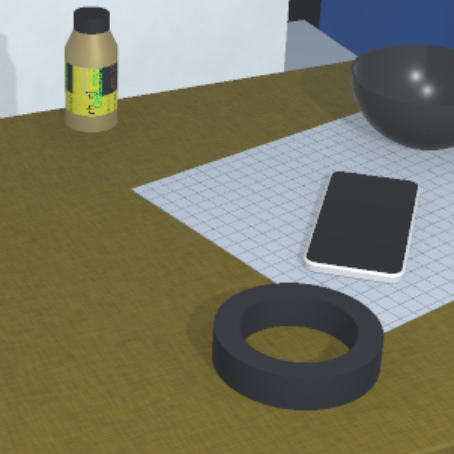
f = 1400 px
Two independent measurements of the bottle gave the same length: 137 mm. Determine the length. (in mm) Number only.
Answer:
137
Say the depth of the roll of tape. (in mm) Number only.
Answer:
1100
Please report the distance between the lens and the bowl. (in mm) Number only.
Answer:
1613
